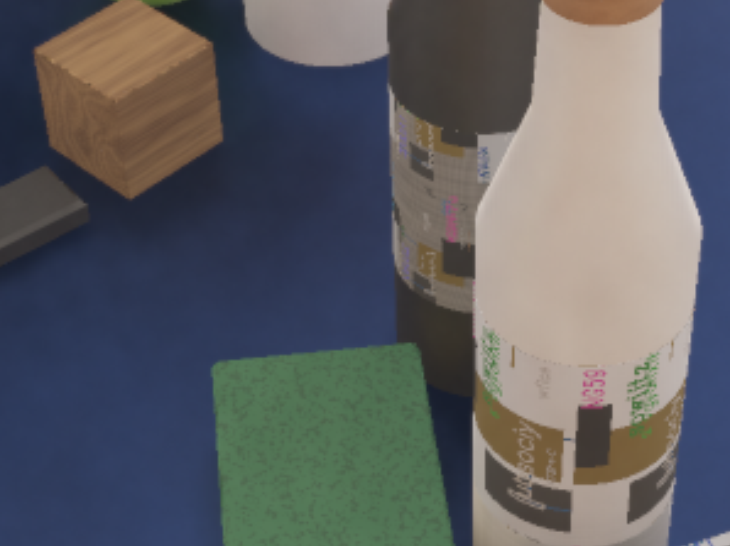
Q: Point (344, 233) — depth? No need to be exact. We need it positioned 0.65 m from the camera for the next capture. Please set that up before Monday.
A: about 0.73 m
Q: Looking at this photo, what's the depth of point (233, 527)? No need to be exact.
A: about 0.59 m
